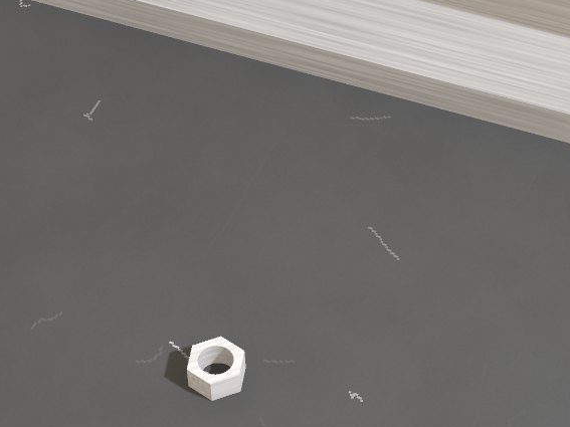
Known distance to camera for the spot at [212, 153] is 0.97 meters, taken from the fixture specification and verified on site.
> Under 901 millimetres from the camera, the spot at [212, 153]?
no
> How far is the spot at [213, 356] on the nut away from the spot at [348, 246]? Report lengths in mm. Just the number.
74
